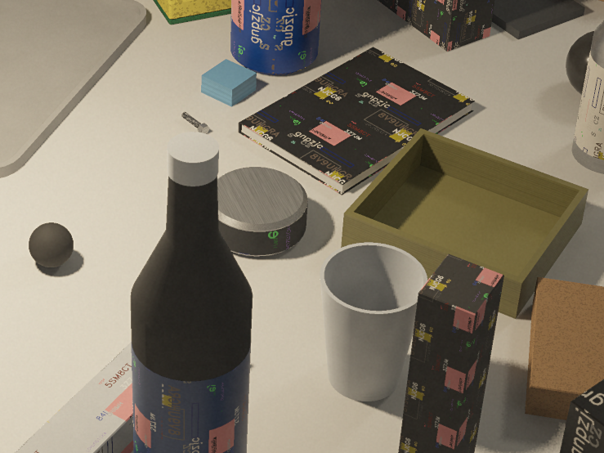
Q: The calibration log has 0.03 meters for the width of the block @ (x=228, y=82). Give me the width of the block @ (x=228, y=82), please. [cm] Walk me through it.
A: Real span = 3.0 cm (from the question)
Answer: 3.0 cm
